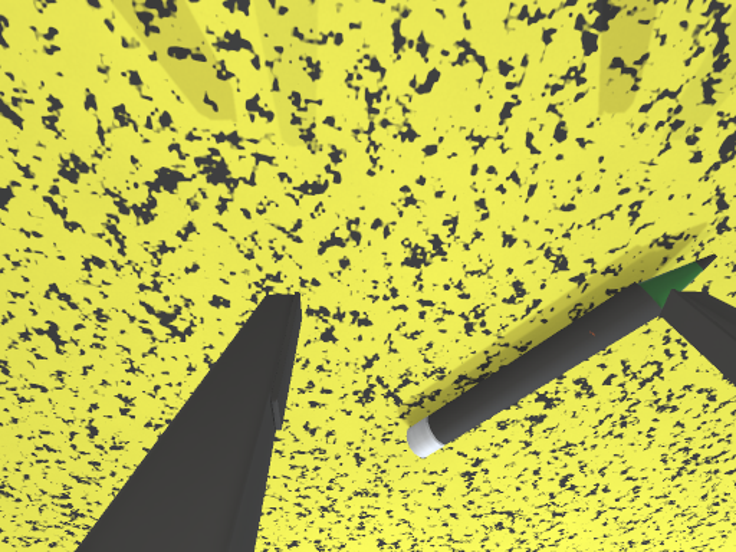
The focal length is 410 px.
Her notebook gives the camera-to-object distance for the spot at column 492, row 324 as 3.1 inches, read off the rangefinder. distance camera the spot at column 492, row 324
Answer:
The depth is 3.1 inches.
